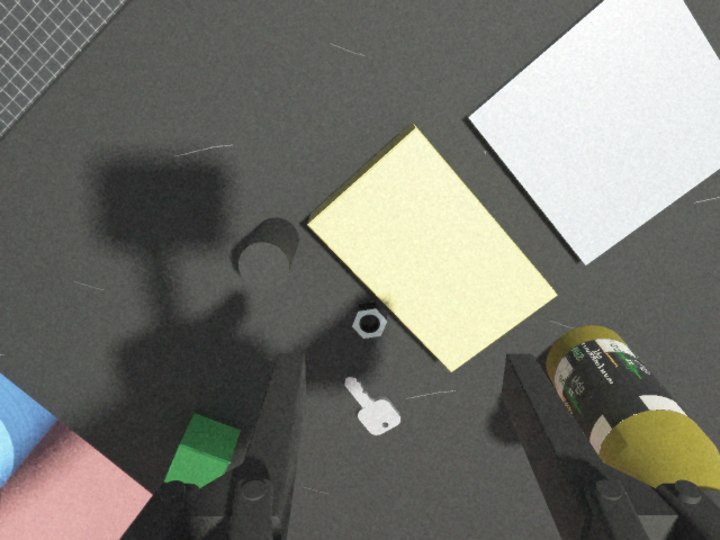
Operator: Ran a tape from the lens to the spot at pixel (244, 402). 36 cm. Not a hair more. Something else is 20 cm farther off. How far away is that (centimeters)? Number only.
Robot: 56
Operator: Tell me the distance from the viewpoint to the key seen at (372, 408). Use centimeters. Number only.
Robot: 35.6
